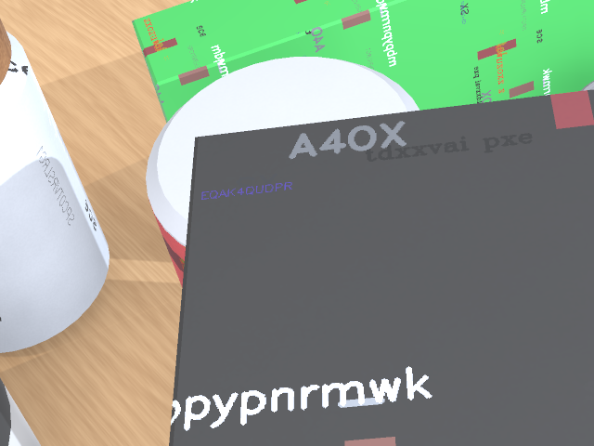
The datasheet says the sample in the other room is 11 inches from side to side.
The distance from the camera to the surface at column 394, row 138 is 8 inches.
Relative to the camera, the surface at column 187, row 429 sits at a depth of 7 inches.
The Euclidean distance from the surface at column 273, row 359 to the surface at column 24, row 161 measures 9 inches.
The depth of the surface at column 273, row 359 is 7 inches.
